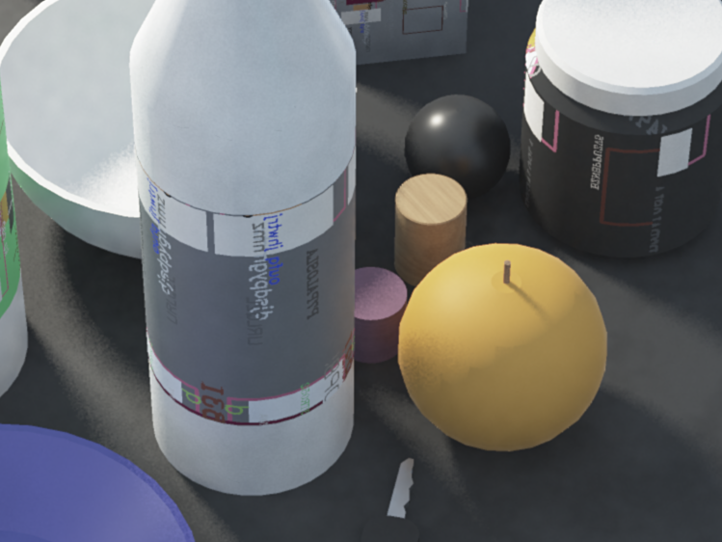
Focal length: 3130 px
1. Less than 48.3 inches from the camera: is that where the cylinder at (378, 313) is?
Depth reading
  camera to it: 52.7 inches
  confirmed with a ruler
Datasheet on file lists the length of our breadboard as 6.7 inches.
no
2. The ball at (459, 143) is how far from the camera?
about 54.7 inches
